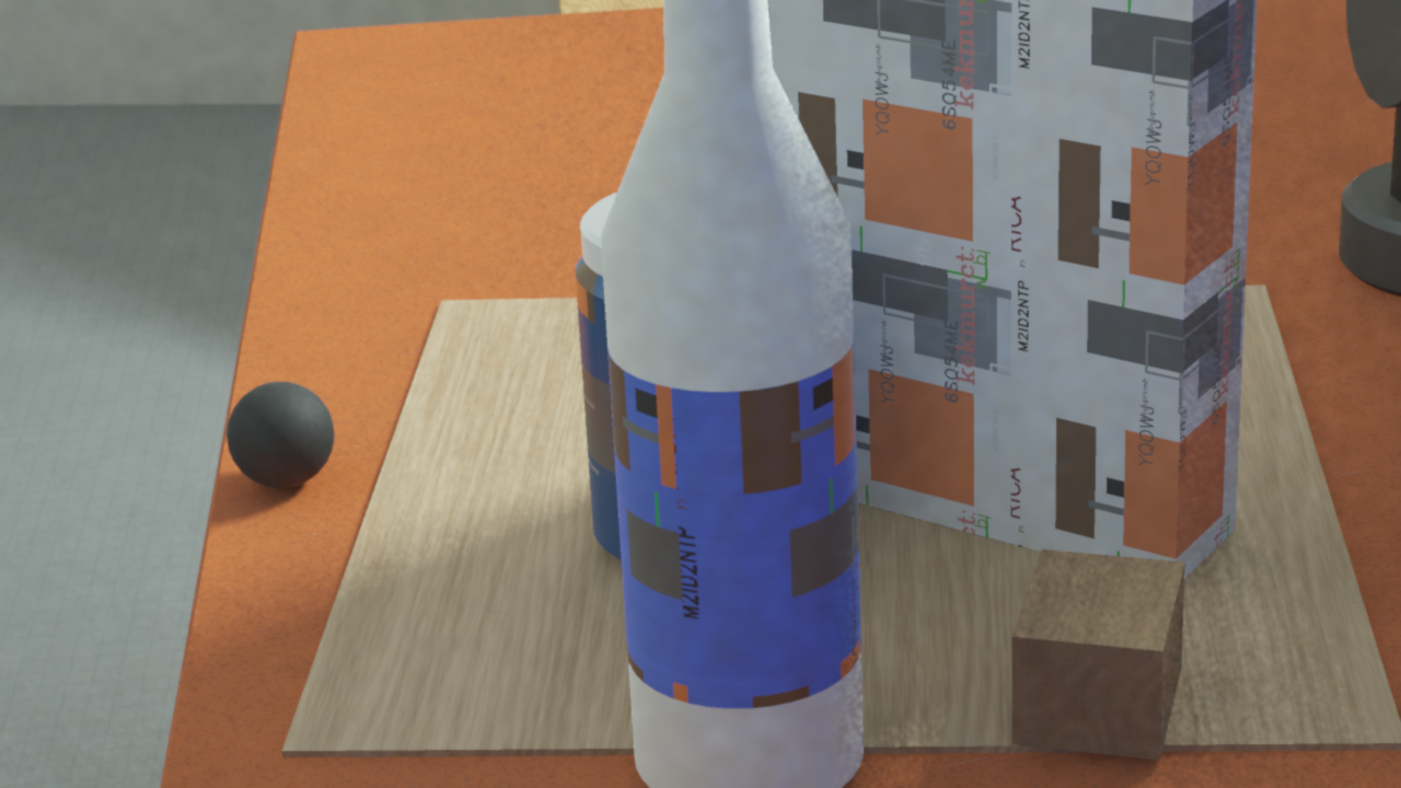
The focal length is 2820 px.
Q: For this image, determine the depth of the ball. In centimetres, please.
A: Approx. 110.6 cm.
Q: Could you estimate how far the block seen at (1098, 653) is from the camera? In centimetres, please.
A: Approx. 90.8 cm.
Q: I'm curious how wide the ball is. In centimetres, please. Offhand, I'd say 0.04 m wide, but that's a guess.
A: Approx. 4.2 cm.
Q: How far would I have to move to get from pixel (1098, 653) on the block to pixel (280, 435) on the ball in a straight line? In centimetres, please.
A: Approx. 36 cm.
